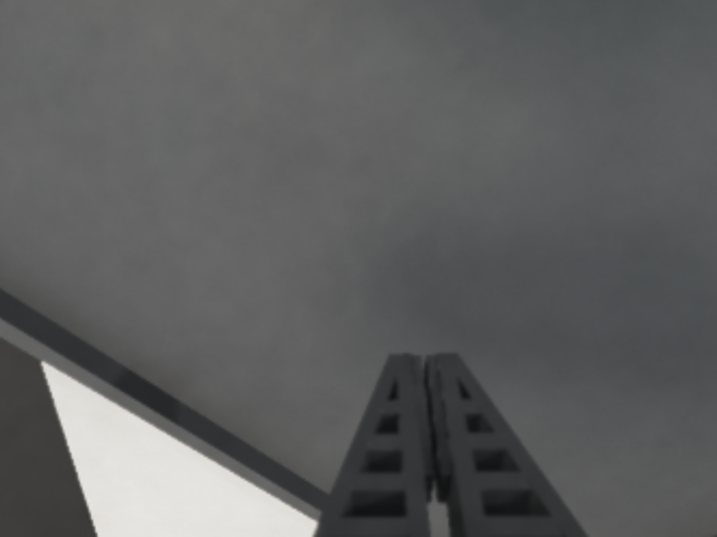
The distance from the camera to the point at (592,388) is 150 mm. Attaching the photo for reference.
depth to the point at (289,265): 126 mm.
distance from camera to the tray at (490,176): 113 mm.
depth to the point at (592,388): 150 mm.
